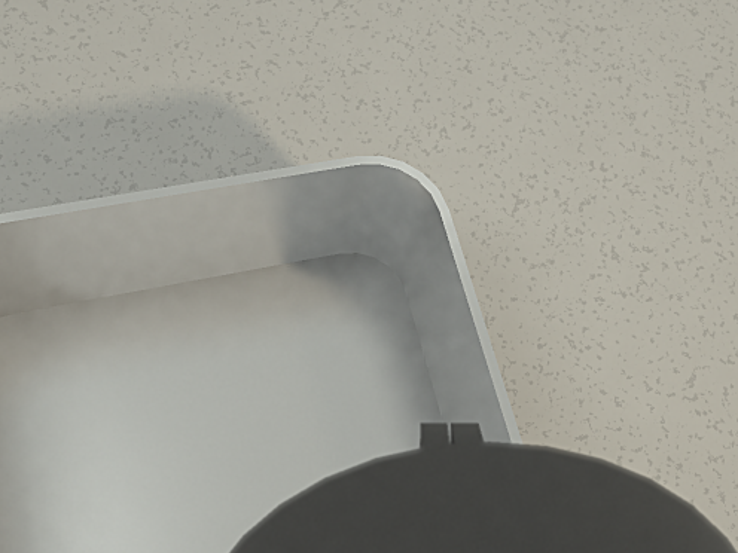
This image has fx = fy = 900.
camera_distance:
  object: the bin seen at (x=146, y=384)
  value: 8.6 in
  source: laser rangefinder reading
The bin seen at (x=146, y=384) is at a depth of 8.6 in.
